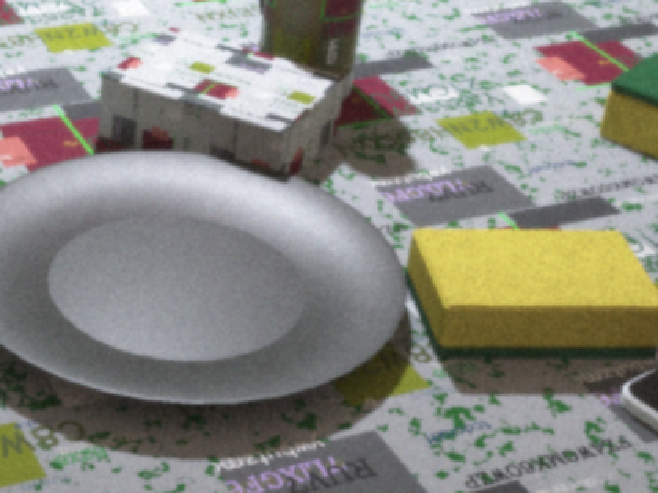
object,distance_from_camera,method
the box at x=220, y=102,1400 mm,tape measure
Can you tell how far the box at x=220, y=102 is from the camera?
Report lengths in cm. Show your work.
Depth = 140.0 cm (as stated)
There's nothing to calculate: the depth is 140.0 cm.
